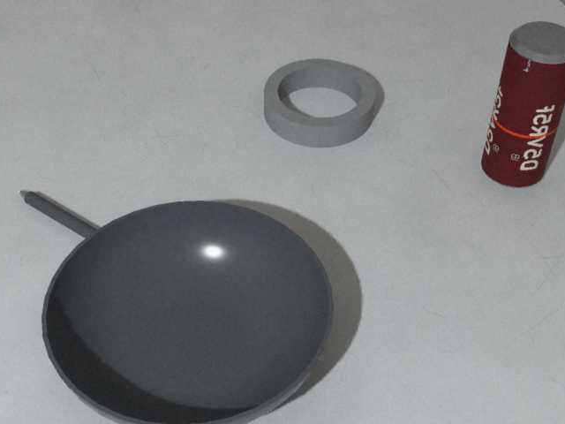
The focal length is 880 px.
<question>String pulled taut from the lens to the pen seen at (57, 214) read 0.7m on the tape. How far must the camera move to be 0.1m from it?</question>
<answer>0.6m.</answer>
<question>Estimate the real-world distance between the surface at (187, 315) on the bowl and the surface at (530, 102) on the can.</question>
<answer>0.304m.</answer>
